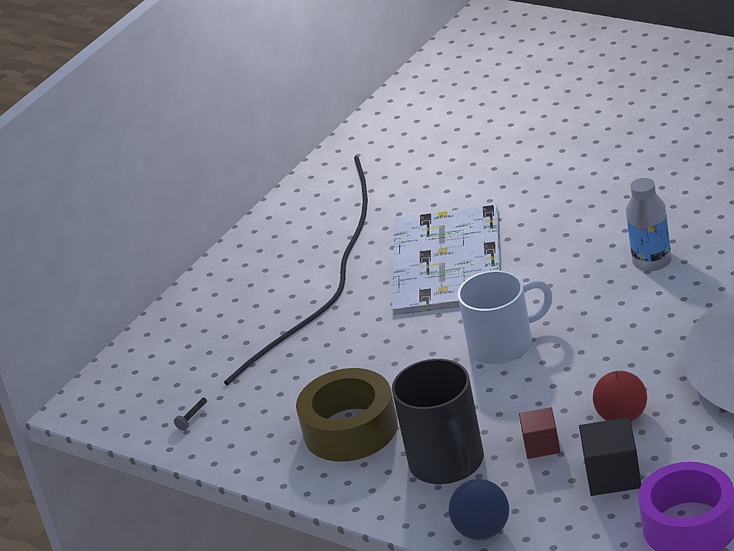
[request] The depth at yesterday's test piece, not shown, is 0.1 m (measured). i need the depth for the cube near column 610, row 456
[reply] The cube near column 610, row 456 is at a depth of 2.41 m.
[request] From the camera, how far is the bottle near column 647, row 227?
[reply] The distance between the lens and the bottle near column 647, row 227 is 2.72 m.
